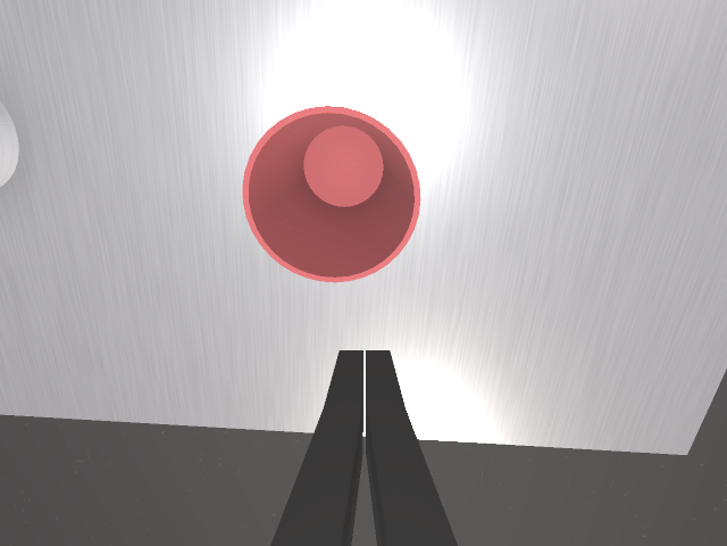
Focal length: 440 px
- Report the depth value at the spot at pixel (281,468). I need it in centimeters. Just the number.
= 127
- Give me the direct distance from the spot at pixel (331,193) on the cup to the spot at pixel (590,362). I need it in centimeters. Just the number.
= 26
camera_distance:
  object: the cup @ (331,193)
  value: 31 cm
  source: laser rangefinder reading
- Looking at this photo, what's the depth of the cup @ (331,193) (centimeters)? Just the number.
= 31
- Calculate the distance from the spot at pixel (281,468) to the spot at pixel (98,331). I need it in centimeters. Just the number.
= 103
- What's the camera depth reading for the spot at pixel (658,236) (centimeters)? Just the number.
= 32
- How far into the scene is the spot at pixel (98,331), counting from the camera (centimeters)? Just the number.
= 36
